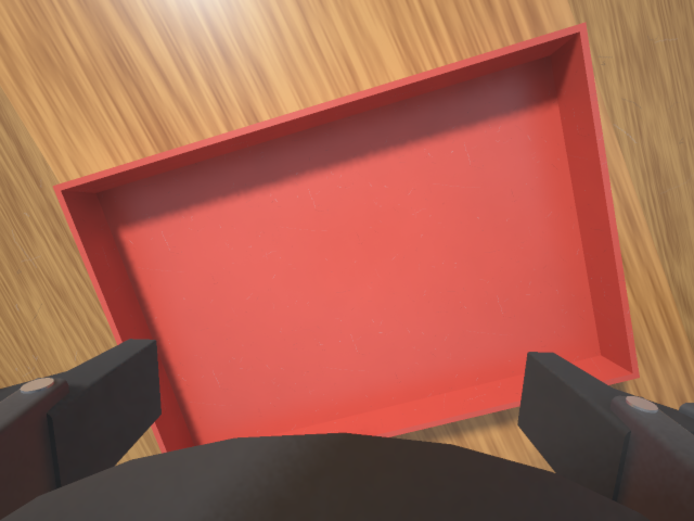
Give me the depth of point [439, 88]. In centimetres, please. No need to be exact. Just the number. 20
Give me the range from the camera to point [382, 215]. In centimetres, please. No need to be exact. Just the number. 21
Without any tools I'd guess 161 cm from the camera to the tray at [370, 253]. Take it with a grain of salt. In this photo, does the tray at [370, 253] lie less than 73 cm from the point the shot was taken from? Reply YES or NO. YES.
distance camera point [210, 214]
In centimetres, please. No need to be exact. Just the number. 21
